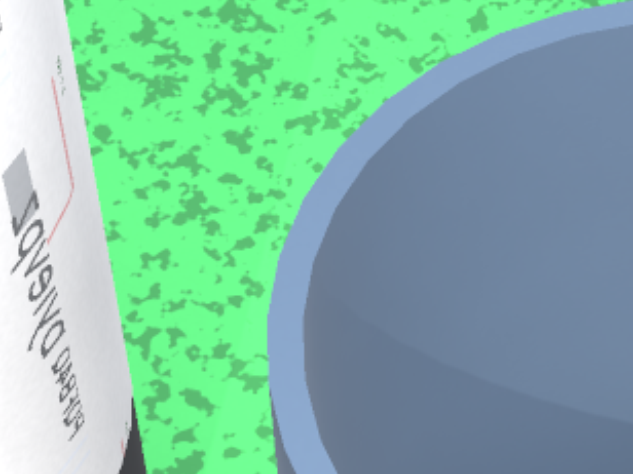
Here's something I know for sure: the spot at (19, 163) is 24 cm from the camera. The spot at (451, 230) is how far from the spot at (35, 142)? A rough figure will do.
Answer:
5 cm
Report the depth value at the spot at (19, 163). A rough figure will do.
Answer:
That's 24 cm.
